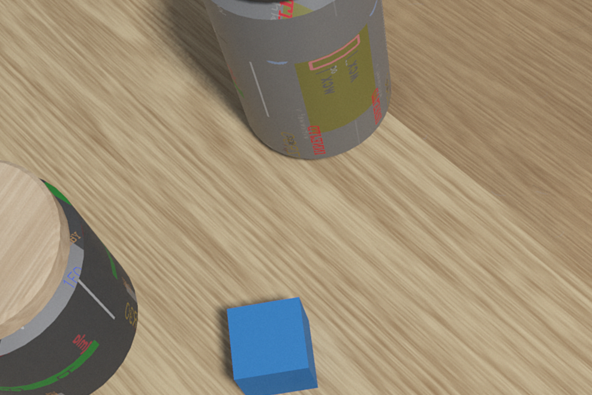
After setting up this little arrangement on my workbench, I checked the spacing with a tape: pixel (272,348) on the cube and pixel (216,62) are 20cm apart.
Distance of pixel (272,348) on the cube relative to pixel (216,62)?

20cm

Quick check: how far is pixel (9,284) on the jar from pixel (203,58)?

roughly 22.6cm

